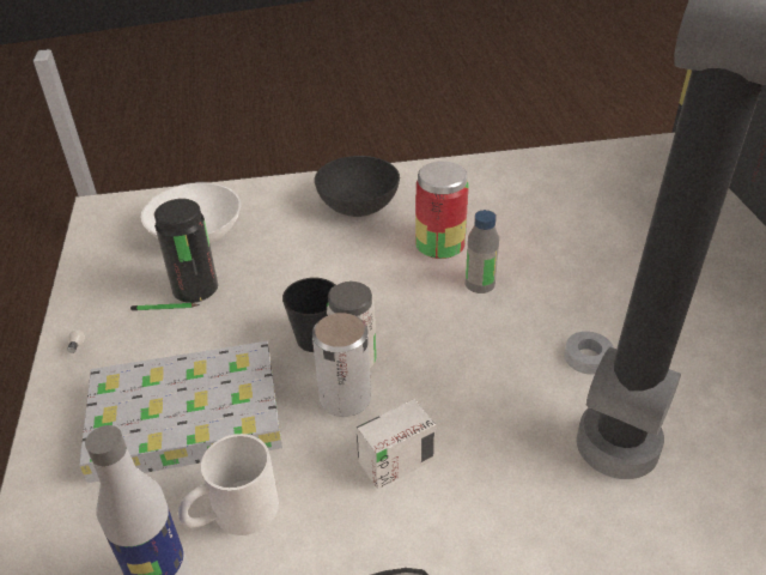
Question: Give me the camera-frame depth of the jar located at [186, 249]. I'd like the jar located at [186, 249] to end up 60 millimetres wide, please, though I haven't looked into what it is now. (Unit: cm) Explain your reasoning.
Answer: Actual span: about 6.6 cm
Edge pixels: (163, 256), (209, 244)
Span in pixels = sqrt((209 - 163)^2 + (256 - 244)^2) = 48 px
Focal length: about 750 px
Distance = focal length * actual span / span in pixels = 750 * 6.6 / 48 = 103.1 cm
